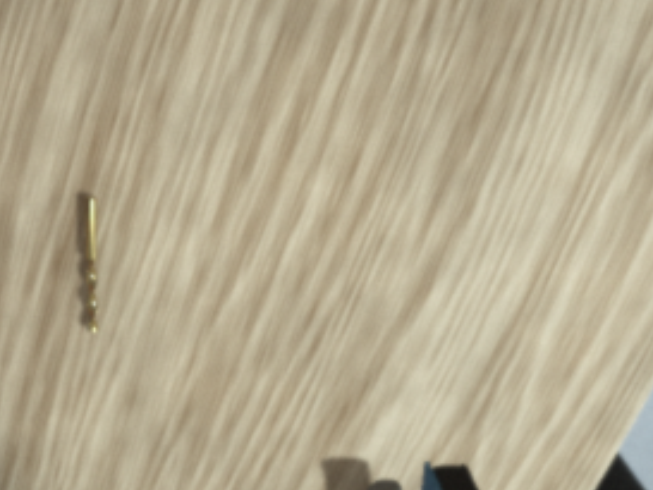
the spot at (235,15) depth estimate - 11.2 in
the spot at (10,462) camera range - 13.1 in
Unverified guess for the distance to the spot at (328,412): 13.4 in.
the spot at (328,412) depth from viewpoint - 13.3 in
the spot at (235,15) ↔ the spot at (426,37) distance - 2.9 in
